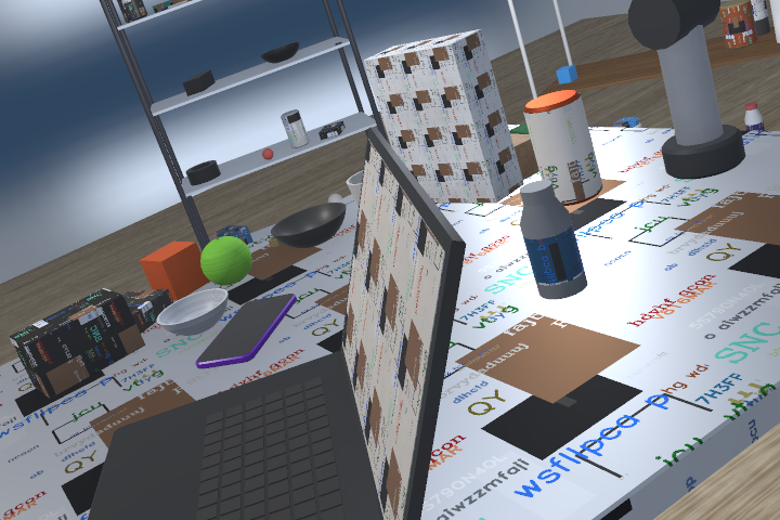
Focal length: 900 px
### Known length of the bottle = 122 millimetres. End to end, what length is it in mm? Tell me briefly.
That's given as 122 millimetres.

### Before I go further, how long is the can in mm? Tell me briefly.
142 millimetres.

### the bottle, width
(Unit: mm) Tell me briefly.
49 millimetres

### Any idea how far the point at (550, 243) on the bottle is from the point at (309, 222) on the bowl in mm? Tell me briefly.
I get 574 millimetres.

